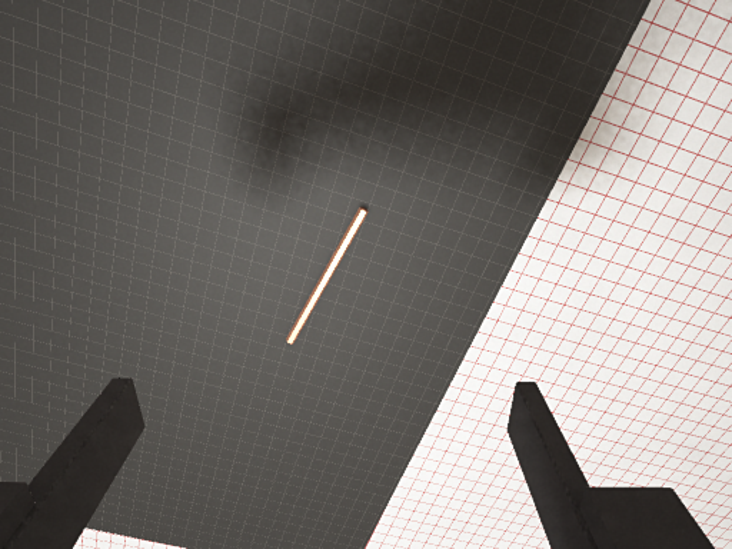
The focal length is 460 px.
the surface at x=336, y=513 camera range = 297mm
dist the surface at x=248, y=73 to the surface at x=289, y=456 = 212mm
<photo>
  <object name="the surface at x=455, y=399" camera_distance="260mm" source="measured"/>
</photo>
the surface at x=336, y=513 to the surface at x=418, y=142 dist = 244mm
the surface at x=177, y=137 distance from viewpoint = 196mm
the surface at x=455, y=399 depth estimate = 260mm
